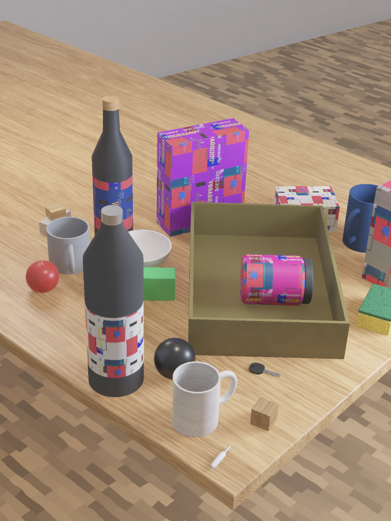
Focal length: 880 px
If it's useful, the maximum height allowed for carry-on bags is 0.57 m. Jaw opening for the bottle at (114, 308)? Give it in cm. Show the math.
Distance ≈ 129.1 cm
Opposite edges: (84, 301), (143, 301)
Span in the image = 143 − 84 = 59 px
Real span = distance × span in the image ÷ focal length = 129.1 × 59 ÷ 880 = 8.7 cm
